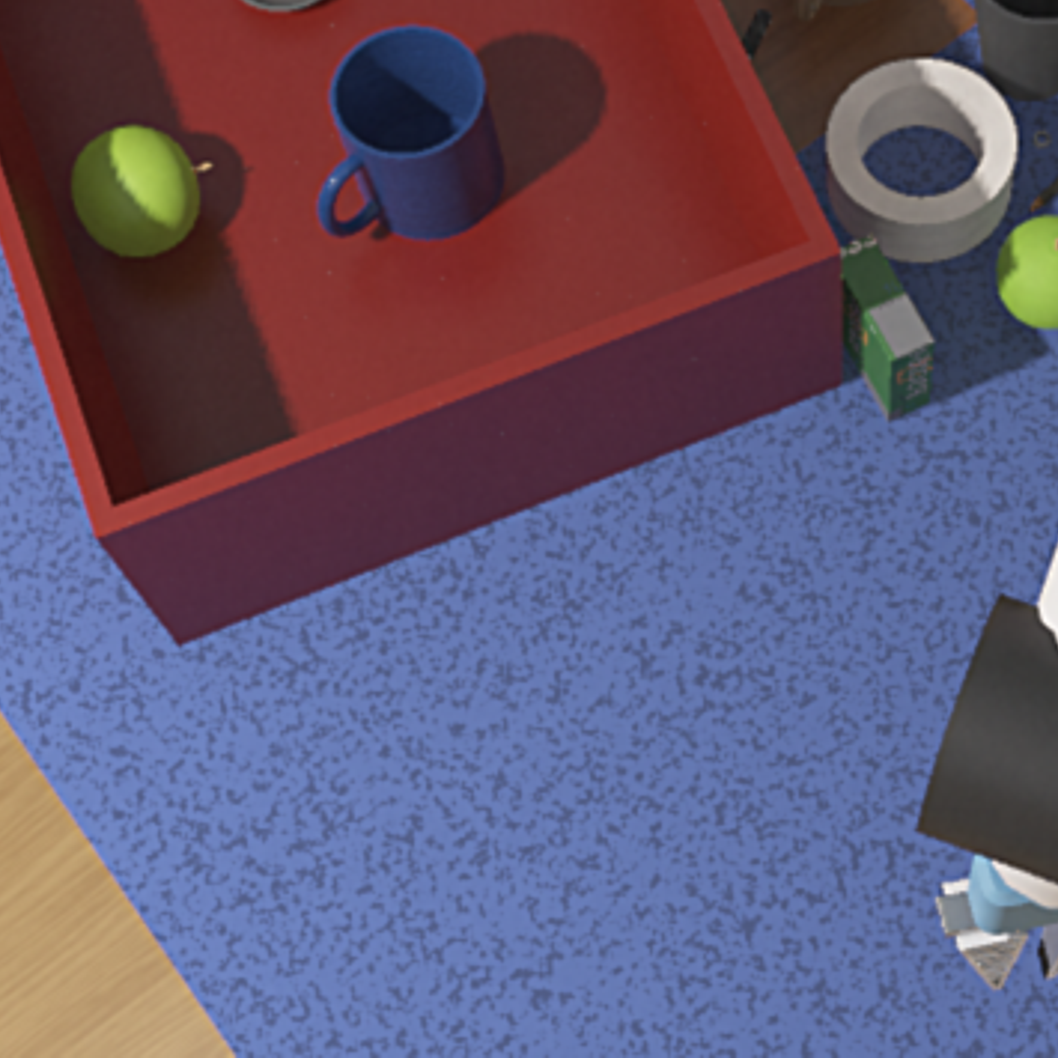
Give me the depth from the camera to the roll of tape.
1.5 metres, roughly.
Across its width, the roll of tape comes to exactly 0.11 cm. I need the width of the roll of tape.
That 0.11 cm doesn't fit this picture. I'd estimate 0.11 metres.
